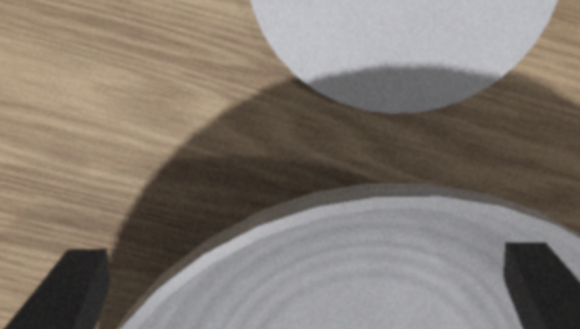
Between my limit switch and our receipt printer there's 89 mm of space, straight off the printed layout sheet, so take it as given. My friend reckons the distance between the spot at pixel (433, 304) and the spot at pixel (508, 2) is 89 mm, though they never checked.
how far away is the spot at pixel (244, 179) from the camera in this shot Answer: Approx. 277 mm
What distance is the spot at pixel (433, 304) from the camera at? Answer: Approx. 293 mm
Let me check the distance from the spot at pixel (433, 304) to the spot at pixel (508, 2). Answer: Approx. 94 mm
